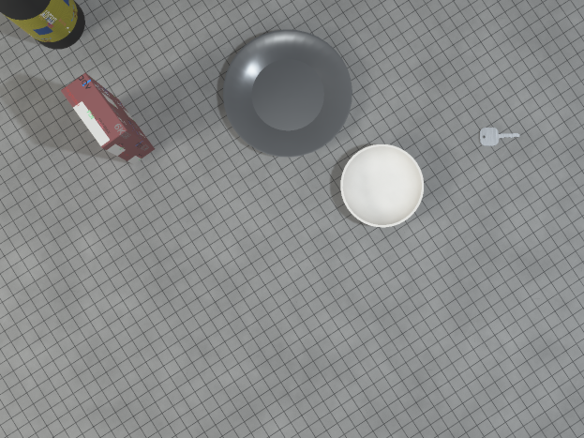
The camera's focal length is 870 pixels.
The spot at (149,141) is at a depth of 1216 millimetres.
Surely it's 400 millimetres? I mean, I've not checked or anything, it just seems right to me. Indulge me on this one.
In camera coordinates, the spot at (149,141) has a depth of 1216 millimetres.
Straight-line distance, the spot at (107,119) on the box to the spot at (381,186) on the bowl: 386 millimetres.
